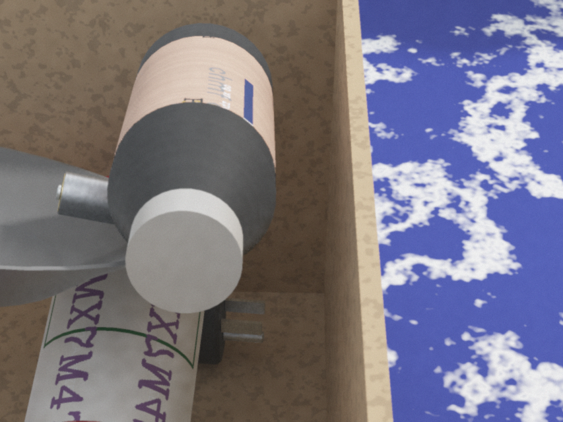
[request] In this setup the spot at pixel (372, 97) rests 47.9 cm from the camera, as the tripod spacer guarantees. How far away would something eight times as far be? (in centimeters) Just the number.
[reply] 383.2
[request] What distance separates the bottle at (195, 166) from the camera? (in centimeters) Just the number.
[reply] 22.4
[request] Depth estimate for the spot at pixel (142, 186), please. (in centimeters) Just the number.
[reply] 22.5
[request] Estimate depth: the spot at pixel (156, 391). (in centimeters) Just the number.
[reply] 28
